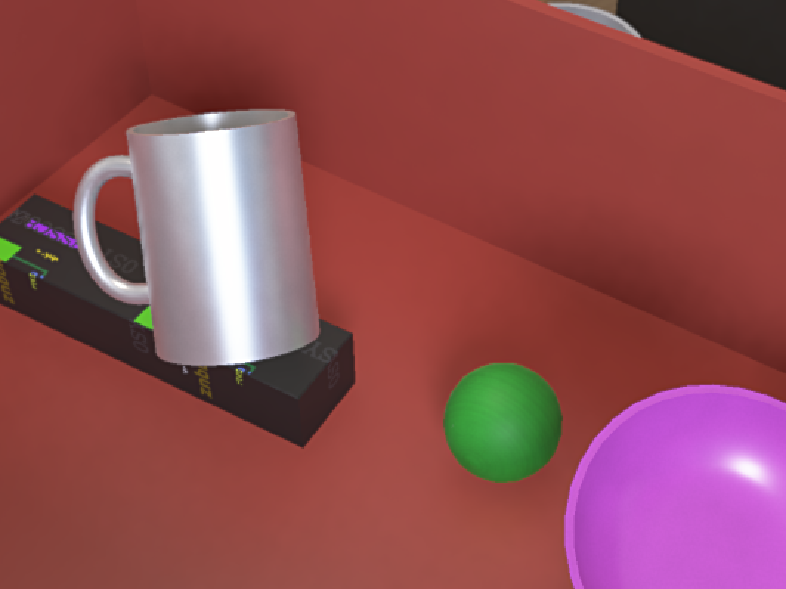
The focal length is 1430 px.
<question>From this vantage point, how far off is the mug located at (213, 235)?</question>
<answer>62.5 cm</answer>
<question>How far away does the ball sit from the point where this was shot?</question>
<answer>65.5 cm</answer>
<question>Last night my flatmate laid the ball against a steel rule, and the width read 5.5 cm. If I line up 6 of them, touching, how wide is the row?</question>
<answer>33 cm</answer>
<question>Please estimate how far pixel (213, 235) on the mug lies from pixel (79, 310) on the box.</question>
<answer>14.1 cm</answer>
